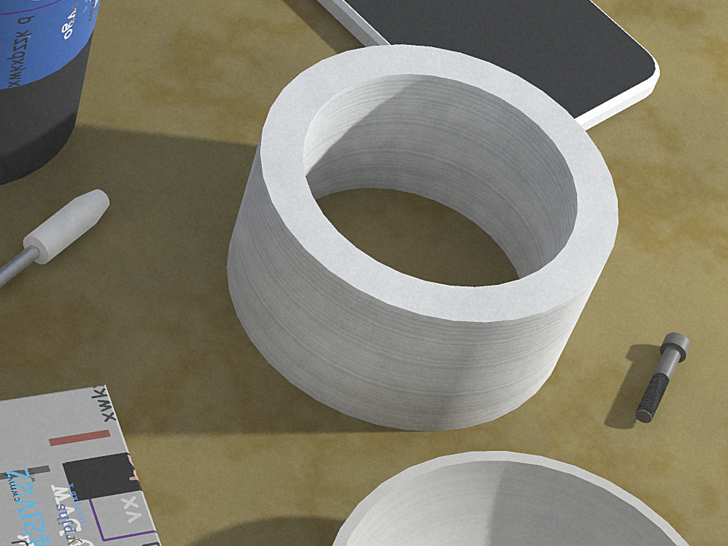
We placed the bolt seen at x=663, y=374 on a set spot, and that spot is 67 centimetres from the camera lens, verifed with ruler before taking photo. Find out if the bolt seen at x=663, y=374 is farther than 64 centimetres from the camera yes
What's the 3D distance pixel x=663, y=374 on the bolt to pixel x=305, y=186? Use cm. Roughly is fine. 13 centimetres
